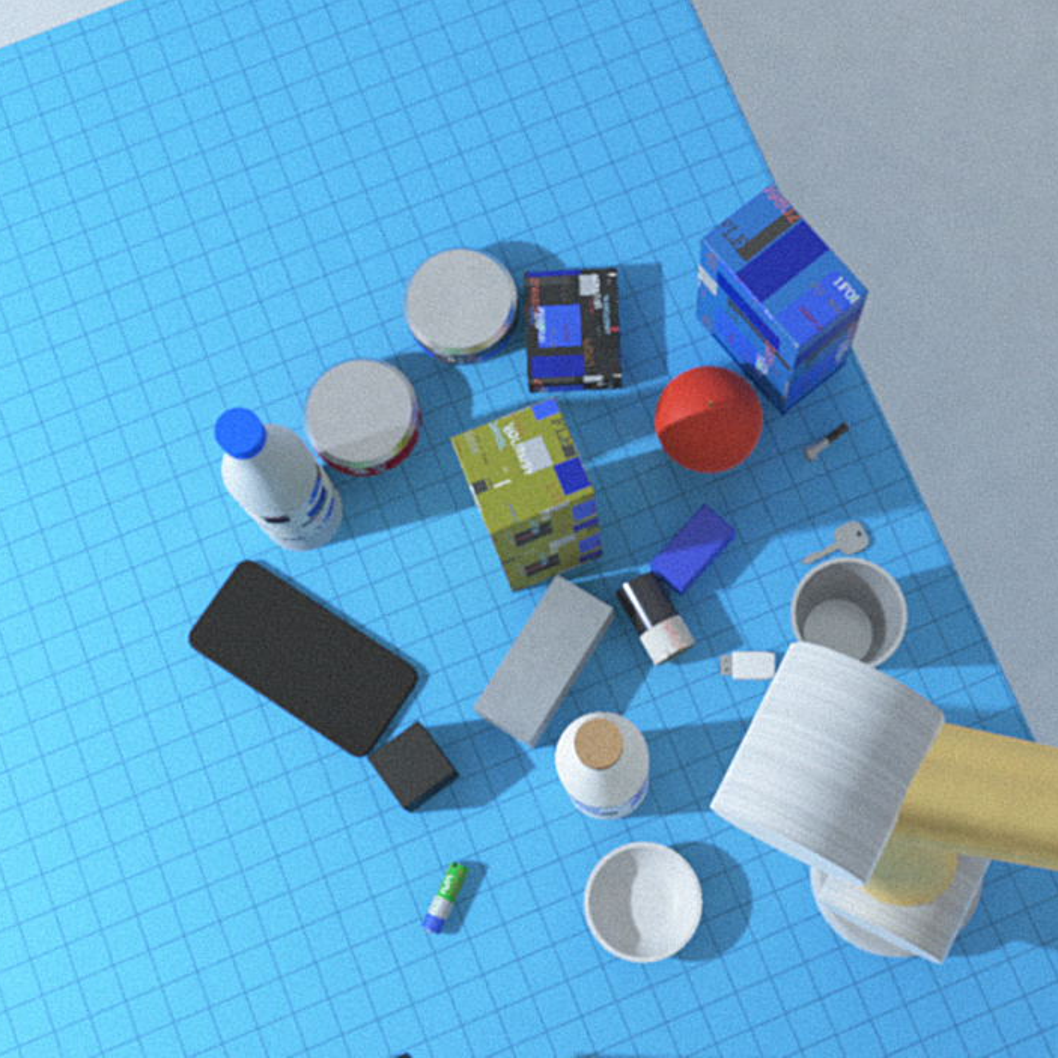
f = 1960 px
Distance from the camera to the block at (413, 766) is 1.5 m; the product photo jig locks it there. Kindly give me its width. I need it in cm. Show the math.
Distance from the camera ≈ 150.0 cm (given)
Opposite edges: (388, 786), (438, 748)
Apparent size = sqrt((438 - 388)^2 + (786 - 748)^2) = 63 px
True size = distance from the camera * apparent size / focal length = 150.0 * 63 / 1960 = 4.8 cm
